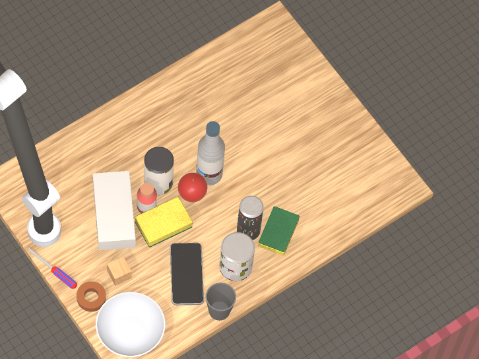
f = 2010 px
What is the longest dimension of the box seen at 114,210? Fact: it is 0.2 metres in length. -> 0.2 metres
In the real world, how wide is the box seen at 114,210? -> 0.09 metres
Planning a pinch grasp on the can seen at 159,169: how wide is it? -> 0.07 metres
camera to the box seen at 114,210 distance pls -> 5.07 metres
